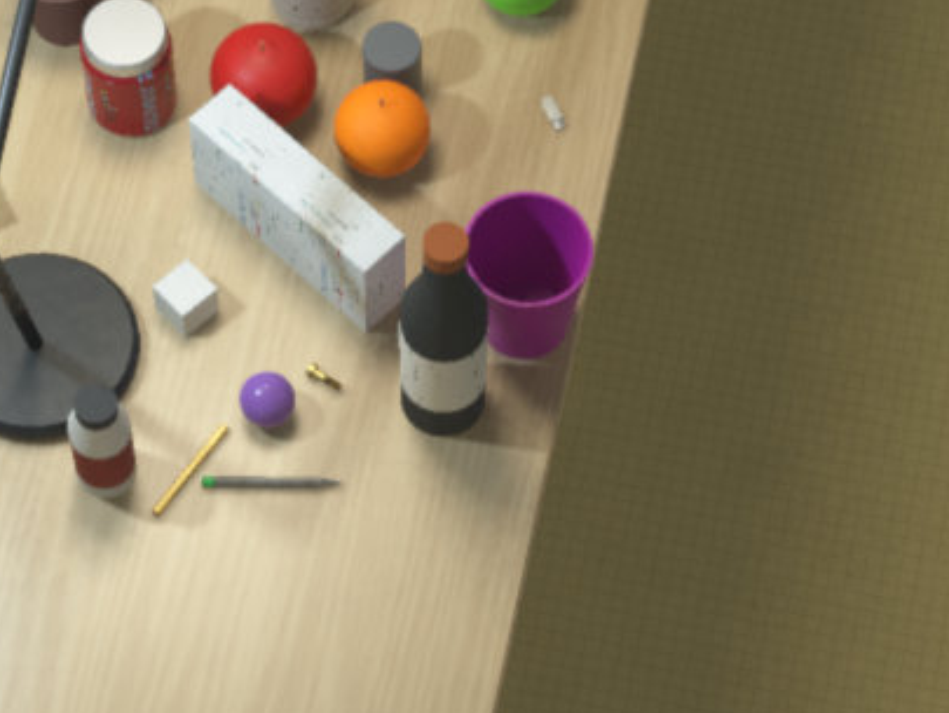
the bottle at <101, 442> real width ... 0.04 m
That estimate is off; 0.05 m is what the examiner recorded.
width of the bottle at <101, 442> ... 0.05 m
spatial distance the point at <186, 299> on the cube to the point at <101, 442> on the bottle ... 0.19 m
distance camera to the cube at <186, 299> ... 3.29 m
